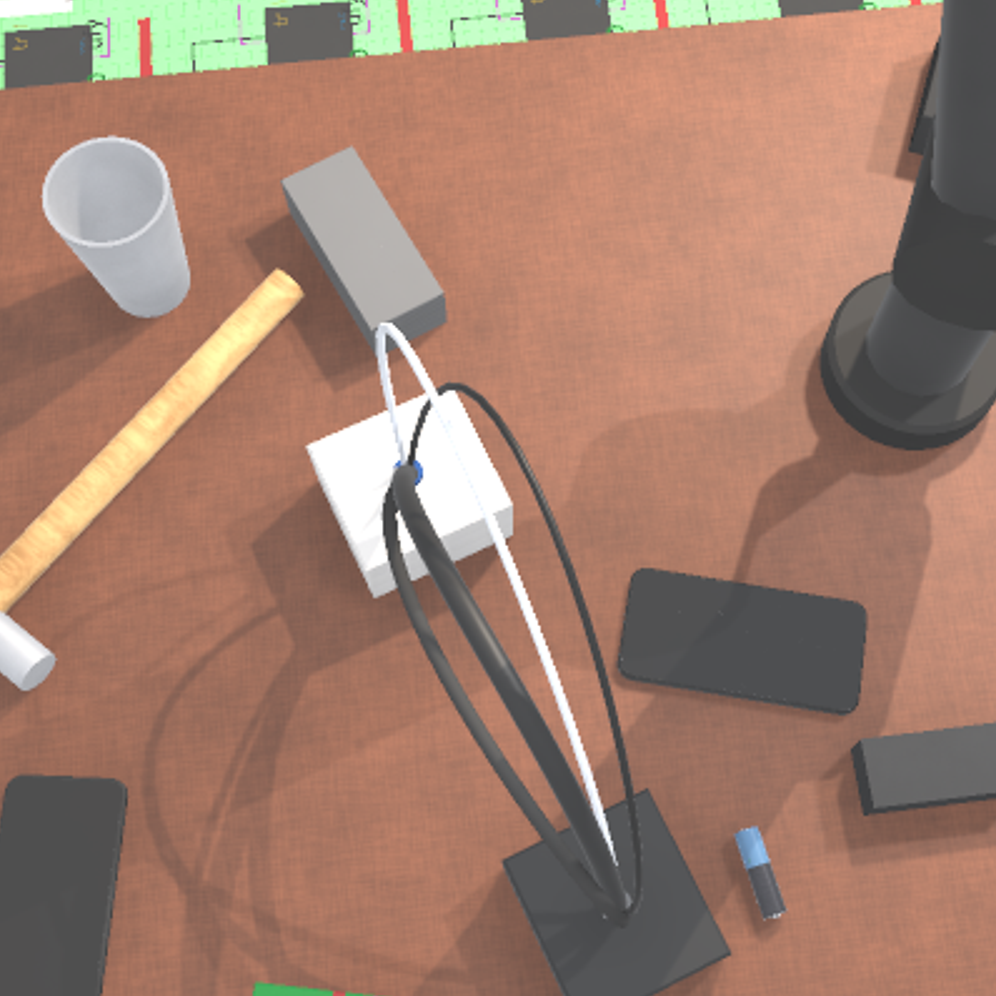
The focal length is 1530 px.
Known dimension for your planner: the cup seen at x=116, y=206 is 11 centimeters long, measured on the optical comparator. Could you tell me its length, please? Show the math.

Physical size ≈ 11.0 cm, as given
No estimate is needed, so the answer is 11.0 cm.
